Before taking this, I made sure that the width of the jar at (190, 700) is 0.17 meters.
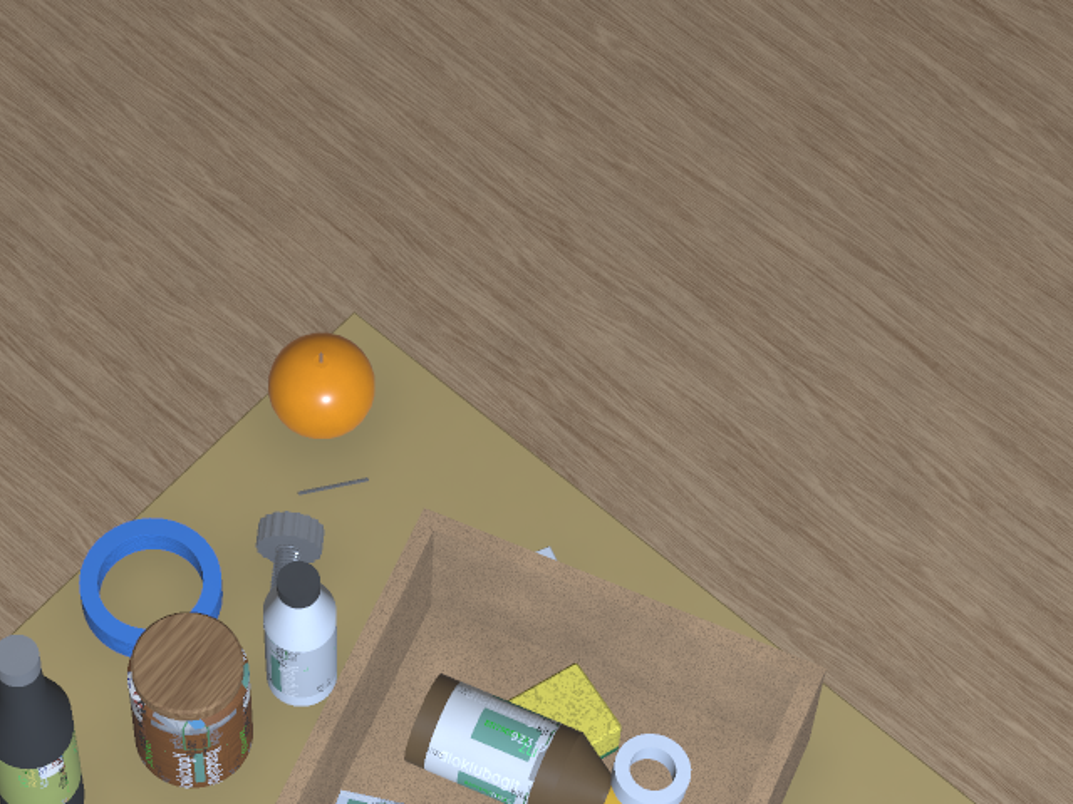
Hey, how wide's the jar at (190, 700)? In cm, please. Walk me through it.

True size = 17.0 cm (as stated)
There's nothing to calculate: the width is 17.0 cm.
